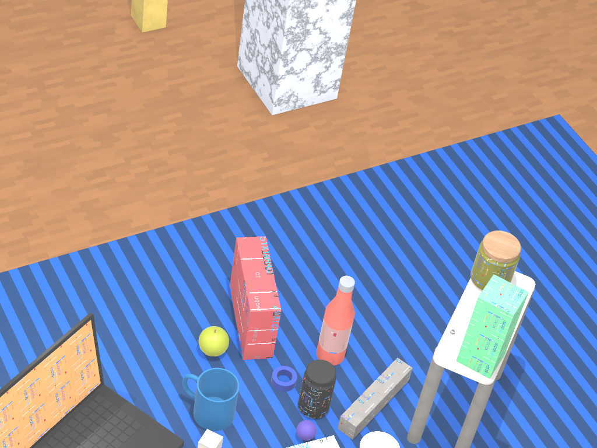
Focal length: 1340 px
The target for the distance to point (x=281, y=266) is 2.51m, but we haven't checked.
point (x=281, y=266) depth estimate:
2.95m
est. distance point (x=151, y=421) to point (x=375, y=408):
0.44m
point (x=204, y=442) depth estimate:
2.57m
